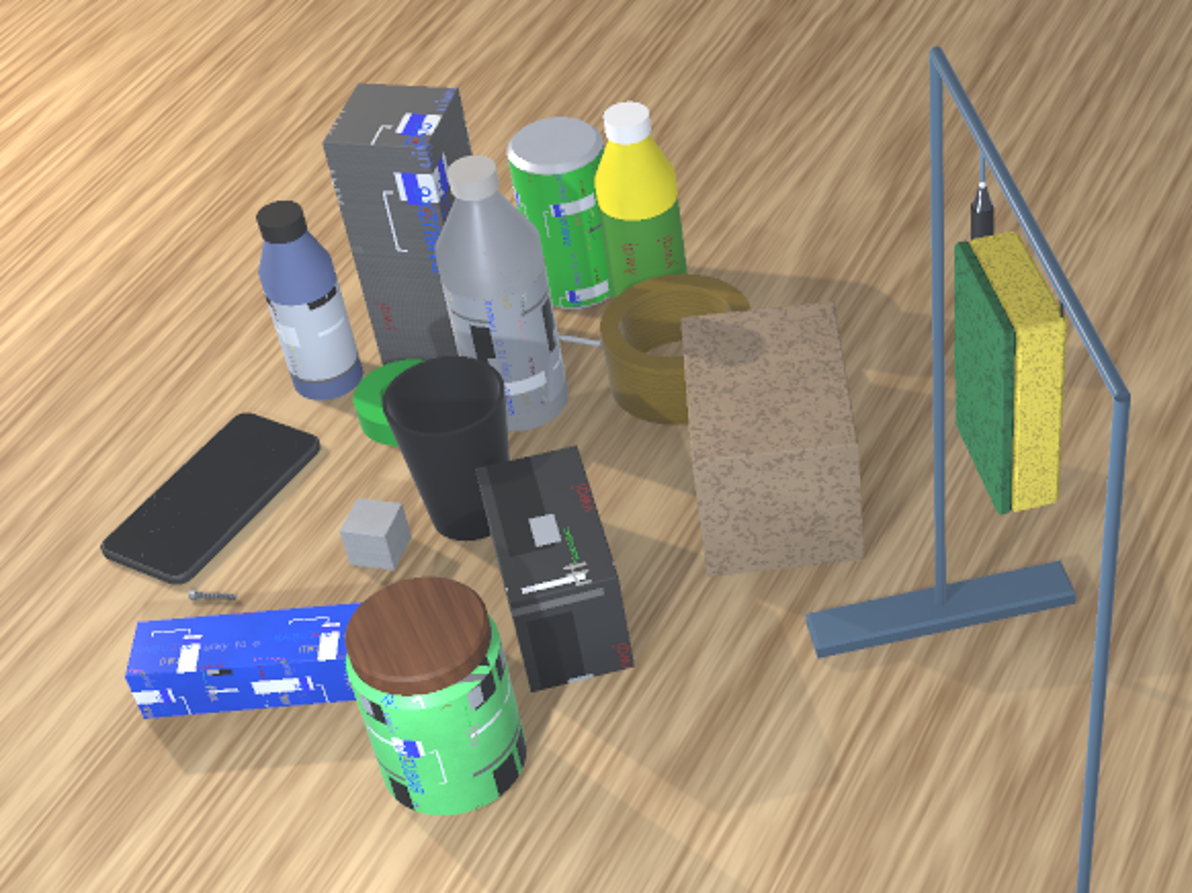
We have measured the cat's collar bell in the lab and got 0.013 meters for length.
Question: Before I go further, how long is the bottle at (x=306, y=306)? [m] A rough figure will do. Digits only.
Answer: 0.14

